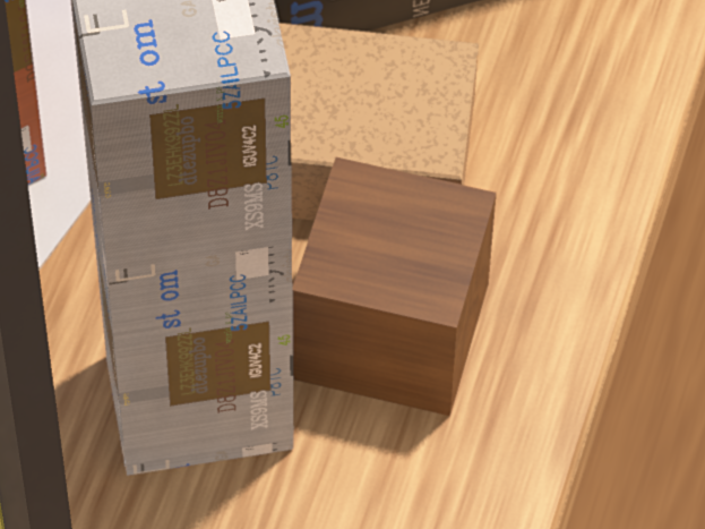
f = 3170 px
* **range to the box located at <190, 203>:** 764 mm
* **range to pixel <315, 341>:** 864 mm
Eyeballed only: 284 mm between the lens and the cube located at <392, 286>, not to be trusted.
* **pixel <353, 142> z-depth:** 893 mm
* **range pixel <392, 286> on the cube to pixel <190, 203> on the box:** 98 mm
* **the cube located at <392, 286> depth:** 847 mm
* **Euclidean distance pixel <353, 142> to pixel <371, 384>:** 70 mm
